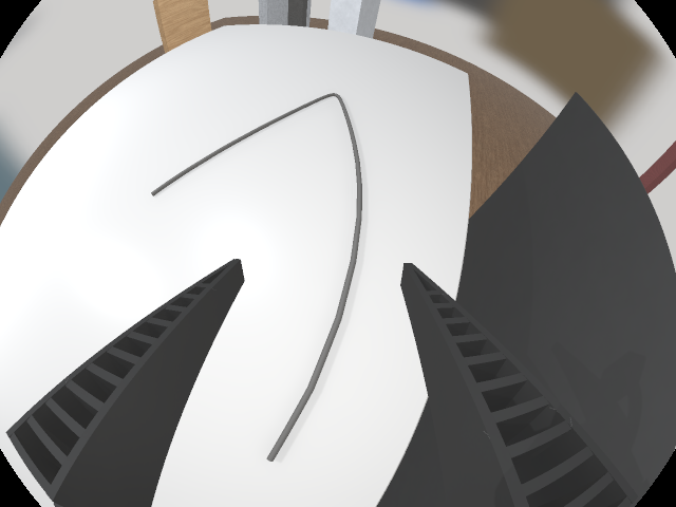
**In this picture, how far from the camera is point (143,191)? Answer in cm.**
21.4 cm

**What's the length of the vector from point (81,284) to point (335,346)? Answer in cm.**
28.3 cm

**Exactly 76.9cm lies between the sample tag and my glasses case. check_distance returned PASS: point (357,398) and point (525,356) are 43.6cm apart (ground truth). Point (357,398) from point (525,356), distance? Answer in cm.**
43.6 cm

